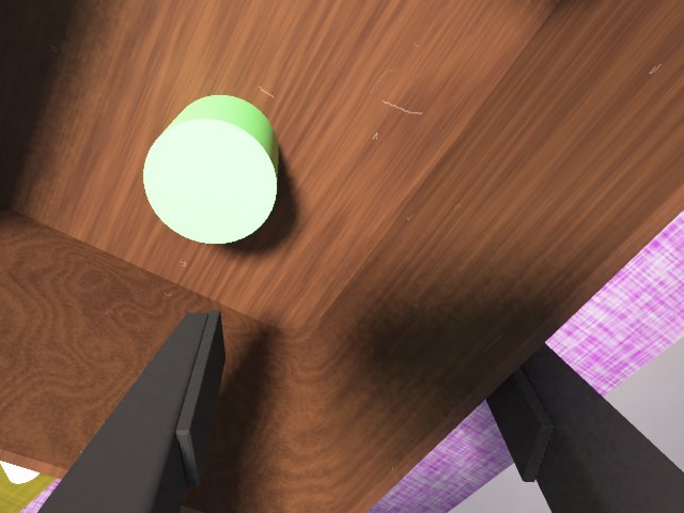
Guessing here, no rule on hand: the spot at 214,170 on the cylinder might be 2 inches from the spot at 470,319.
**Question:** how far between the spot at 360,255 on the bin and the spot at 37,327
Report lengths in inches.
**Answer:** 3.8 inches

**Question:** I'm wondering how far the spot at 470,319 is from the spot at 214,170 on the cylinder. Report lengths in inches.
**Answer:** 2.6 inches

